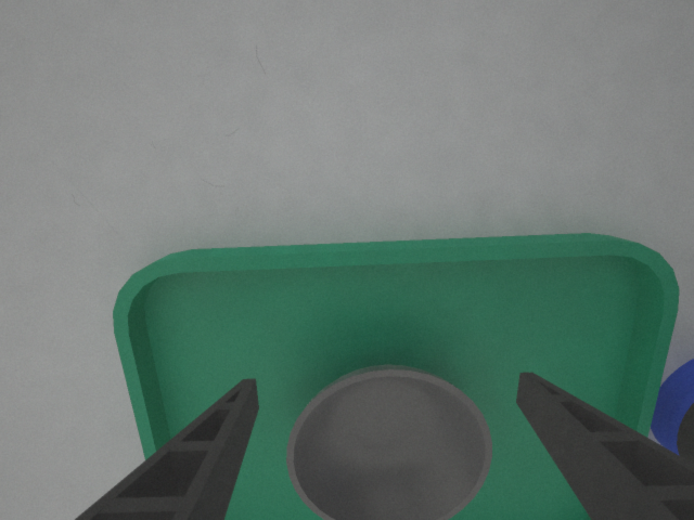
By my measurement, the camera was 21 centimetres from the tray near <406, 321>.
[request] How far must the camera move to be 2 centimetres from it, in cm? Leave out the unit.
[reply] 19
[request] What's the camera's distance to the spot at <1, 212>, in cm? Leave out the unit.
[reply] 19.4
